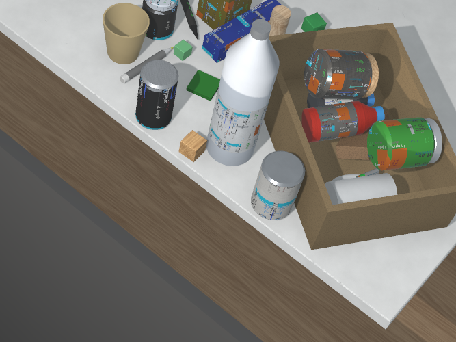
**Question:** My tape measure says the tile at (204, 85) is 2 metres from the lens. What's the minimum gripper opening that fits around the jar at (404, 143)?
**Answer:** 0.09 metres wide.

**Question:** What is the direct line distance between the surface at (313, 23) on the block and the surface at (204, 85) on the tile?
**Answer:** 0.29 metres

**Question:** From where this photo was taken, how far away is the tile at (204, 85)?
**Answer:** Based on your figure, 2 metres.

